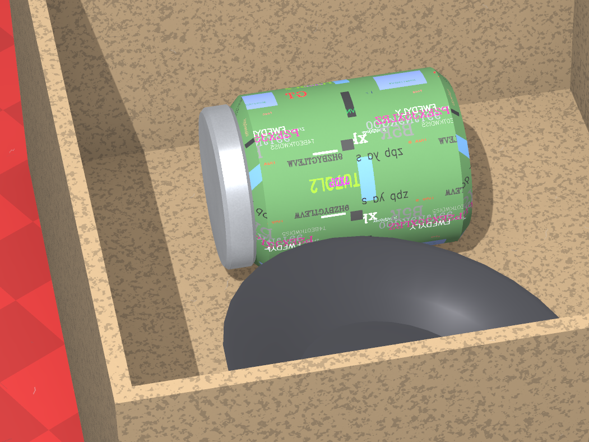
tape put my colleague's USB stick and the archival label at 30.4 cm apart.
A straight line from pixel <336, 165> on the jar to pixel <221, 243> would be 7.5 cm long.
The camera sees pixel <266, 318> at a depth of 135.5 cm.
